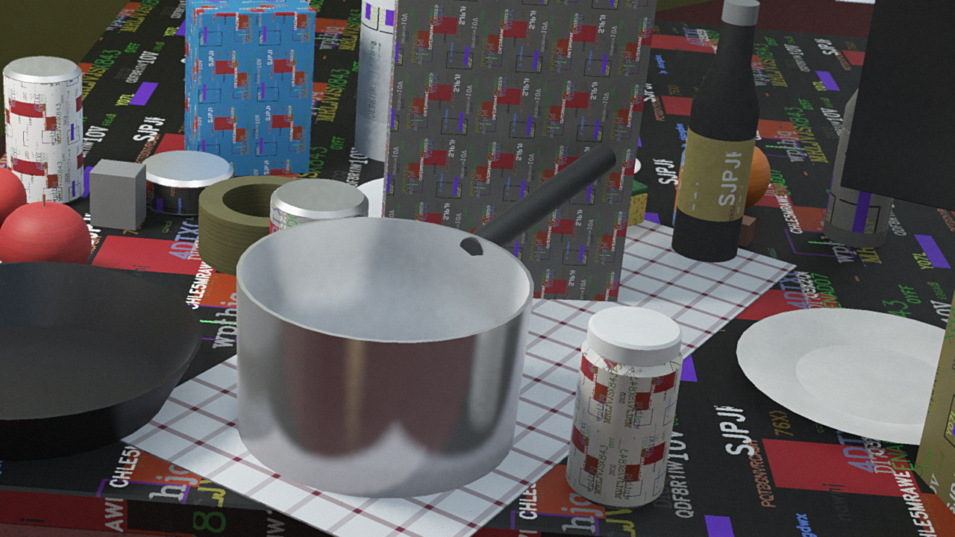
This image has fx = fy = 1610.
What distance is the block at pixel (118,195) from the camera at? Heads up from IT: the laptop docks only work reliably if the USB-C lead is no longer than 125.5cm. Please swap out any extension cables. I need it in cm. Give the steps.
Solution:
Physical span ≈ 4.7 cm
Endpoints: (89, 195), (145, 195)
Span in pixels = 145 - 89 = 56 px
Depth = focal length × physical span / span in pixels = 1610 × 4.7 / 56 = 135.1 cm
